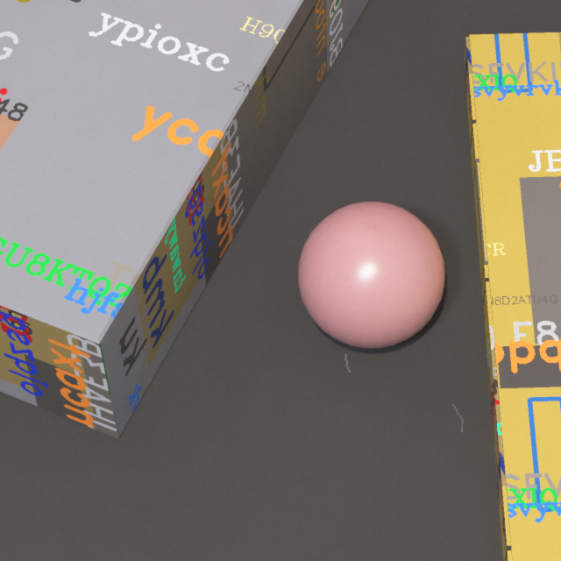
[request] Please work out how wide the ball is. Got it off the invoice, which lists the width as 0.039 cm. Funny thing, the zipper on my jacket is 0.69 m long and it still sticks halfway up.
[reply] I think there's been a mix-up: it looks like 0.039 m, not 0.039 cm.
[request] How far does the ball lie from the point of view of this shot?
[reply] 0.538 m
